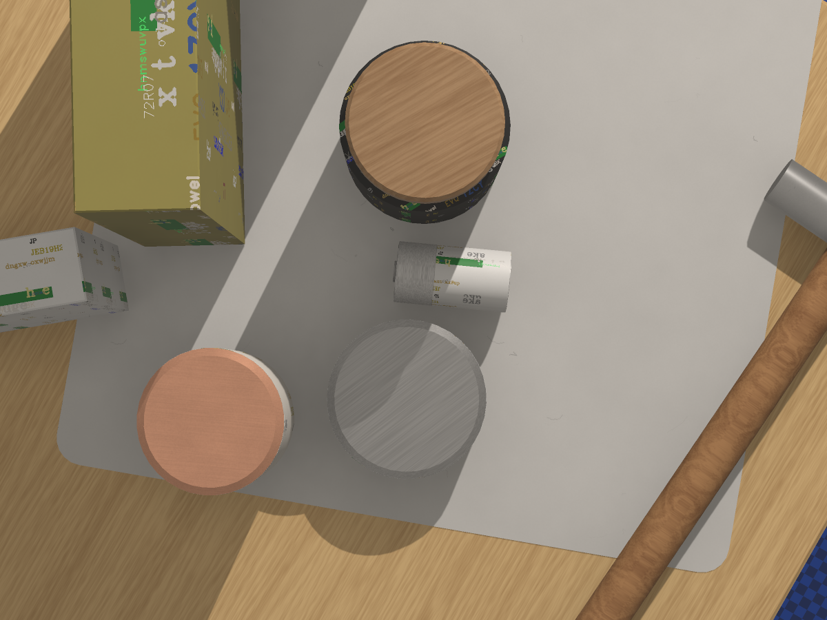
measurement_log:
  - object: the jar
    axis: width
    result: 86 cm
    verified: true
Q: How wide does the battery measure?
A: Looks like 32 mm.
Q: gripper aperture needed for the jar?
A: I think there's been a mix-up: it looks like 86 mm, not 86 cm.
